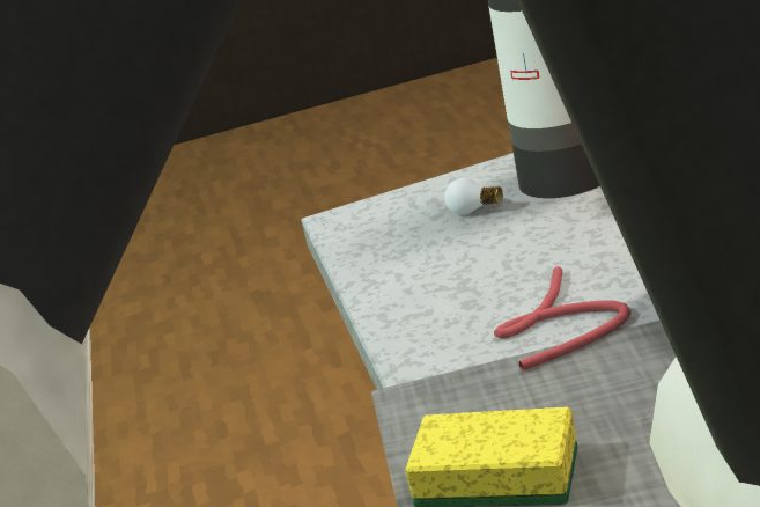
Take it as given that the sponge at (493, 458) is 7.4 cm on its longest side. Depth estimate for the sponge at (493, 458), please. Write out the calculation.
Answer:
True size ~ 7.4 cm (your figure)
Endpoints: (408, 460), (574, 455)
Apparent size = sqrt((574 - 408)**2 + (460 - 455)**2) = 166 px
Focal length ~ 1290 px
Depth = focal length * true size / apparent size = 1290 * 7.4 / 166 = 57.5 cm
